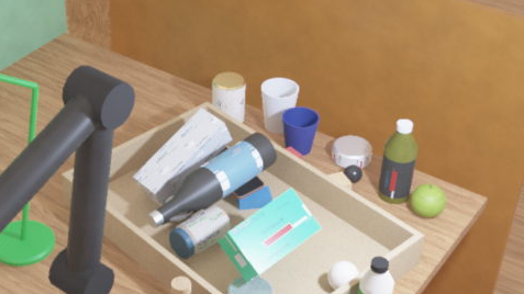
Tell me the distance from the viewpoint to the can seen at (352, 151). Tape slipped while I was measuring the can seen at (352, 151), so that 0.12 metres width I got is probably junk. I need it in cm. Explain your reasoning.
Real size ≈ 8.2 cm
Edges: (332, 150), (370, 153)
Size in pixels = √((370 − 332)² + (153 − 150)²) = 38 px
Focal length ≈ 960 px
Depth = focal length × real size / size in pixels = 960 × 8.2 / 38 = 207.2 cm
